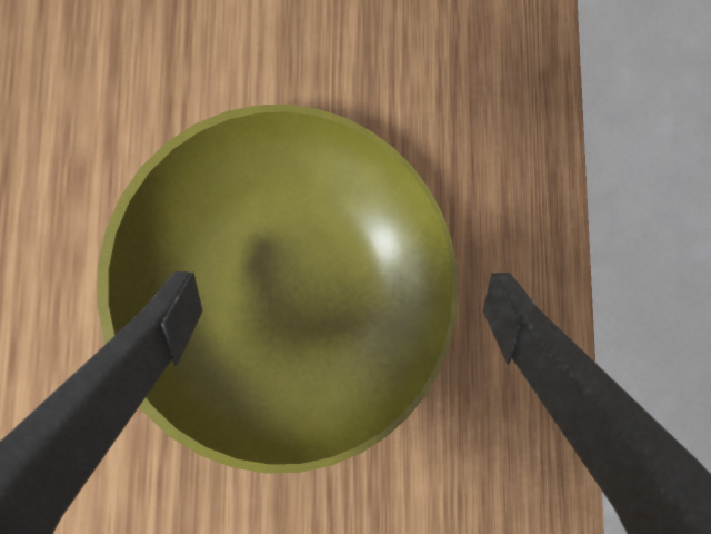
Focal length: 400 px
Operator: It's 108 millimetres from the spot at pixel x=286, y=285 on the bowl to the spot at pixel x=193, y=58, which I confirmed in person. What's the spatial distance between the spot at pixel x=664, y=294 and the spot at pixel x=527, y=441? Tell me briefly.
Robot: I get 1548 millimetres.
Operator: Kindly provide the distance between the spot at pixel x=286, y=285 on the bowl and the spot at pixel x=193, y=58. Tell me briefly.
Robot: I get 108 millimetres.
